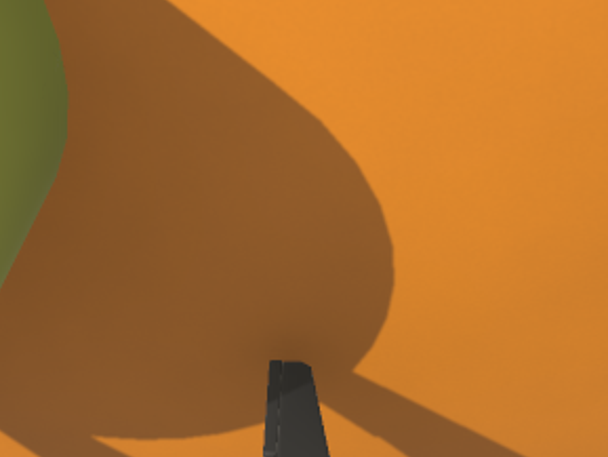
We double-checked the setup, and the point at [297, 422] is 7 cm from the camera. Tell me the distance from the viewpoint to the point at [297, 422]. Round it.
7 cm.

